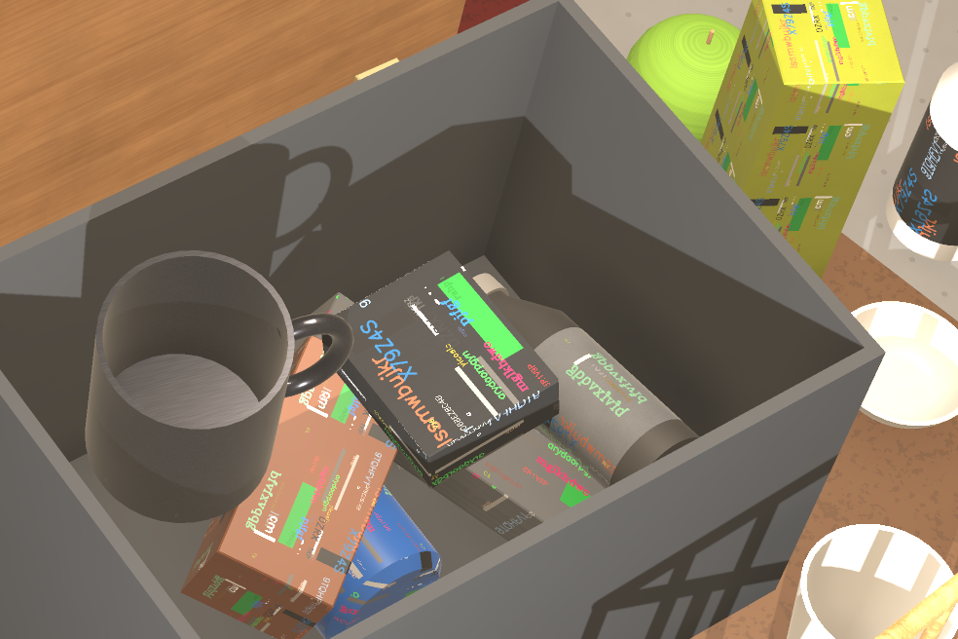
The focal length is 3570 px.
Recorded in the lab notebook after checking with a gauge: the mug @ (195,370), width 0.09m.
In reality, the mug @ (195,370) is 0.09m wide.
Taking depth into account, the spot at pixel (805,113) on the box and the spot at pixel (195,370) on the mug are 0.35m apart.
